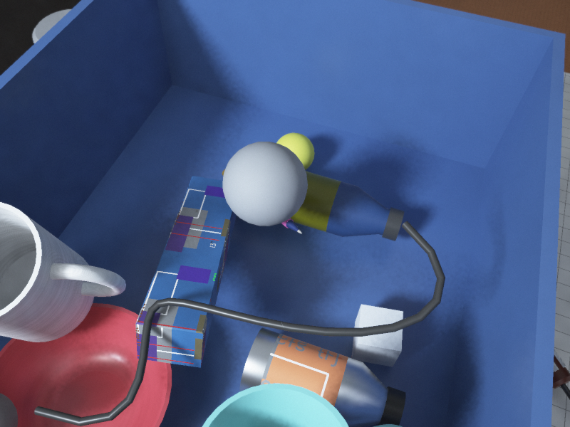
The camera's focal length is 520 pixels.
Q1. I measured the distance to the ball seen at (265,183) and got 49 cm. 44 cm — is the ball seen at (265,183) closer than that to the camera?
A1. no

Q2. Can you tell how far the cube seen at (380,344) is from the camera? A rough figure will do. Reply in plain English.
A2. Depth: 53 cm.

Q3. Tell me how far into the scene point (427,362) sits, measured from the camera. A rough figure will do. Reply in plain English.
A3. 57 cm.

